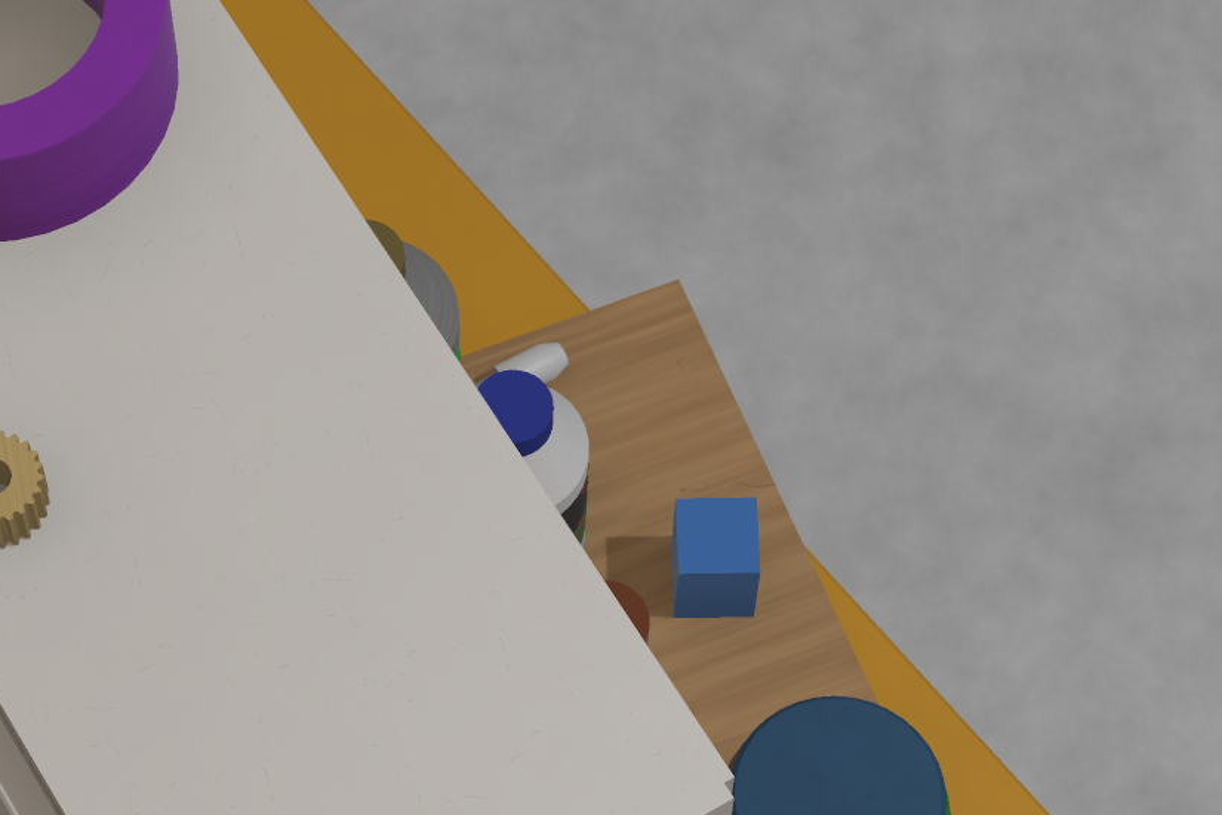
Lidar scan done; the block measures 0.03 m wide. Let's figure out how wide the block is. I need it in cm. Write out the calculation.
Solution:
Real size = 3.0 cm (as stated)
Answer: 3.0 cm
